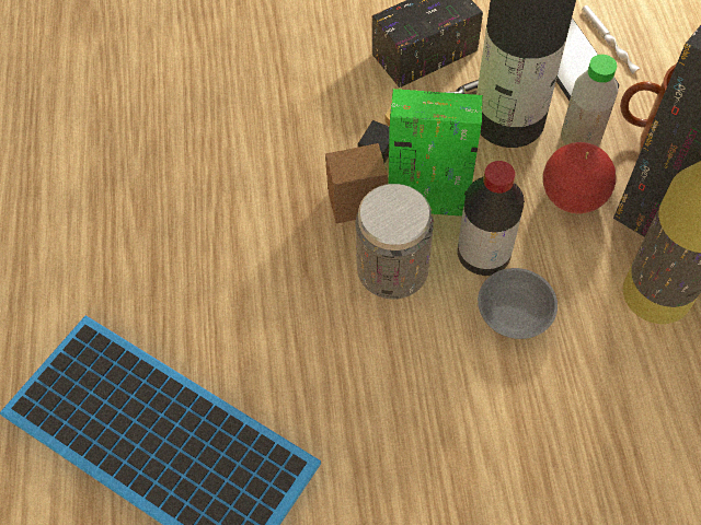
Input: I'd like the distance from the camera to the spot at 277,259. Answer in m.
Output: approximately 1.035 m
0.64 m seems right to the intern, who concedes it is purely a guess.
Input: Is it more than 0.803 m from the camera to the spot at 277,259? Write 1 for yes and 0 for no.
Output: 1
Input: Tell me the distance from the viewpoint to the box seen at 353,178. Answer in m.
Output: approximately 0.992 m
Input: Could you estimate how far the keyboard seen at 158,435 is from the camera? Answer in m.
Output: approximately 0.92 m
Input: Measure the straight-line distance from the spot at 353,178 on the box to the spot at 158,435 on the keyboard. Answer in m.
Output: approximately 0.333 m
